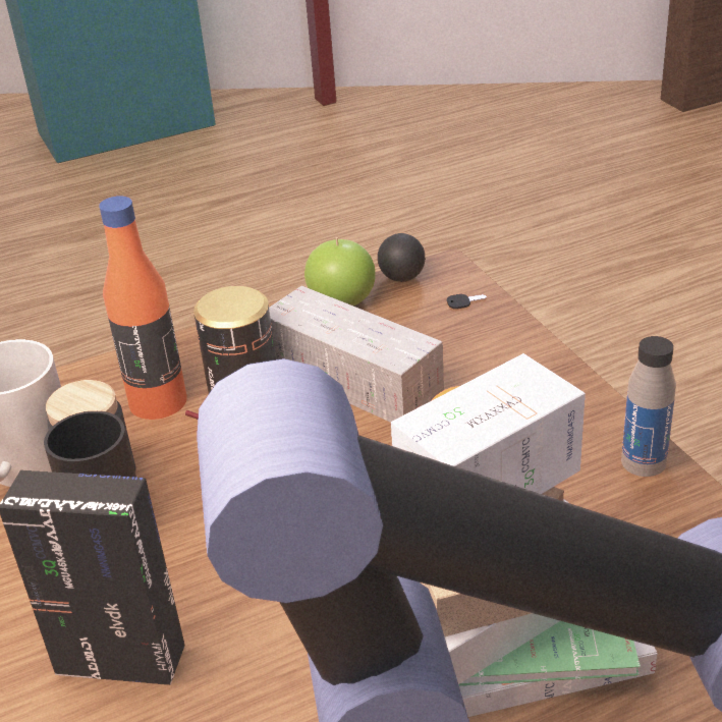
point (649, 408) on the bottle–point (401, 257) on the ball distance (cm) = 41
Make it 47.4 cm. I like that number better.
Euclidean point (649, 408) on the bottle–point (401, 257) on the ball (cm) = 41
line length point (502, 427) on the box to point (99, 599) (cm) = 32.9
